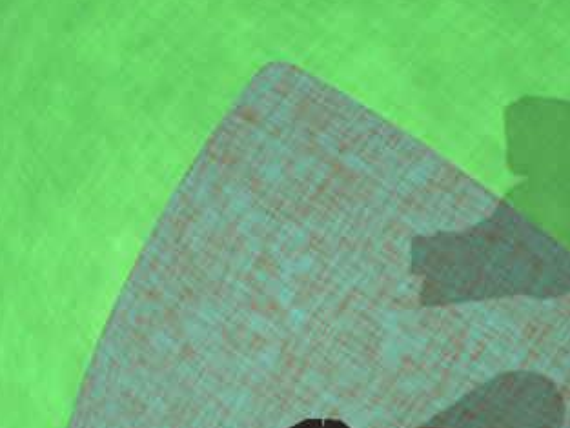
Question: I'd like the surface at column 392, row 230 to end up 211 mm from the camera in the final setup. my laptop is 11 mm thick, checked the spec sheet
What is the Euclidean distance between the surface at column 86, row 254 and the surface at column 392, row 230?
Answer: 211 mm

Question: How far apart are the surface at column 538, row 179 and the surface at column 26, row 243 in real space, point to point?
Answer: 375 mm

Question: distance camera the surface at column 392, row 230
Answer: 204 mm

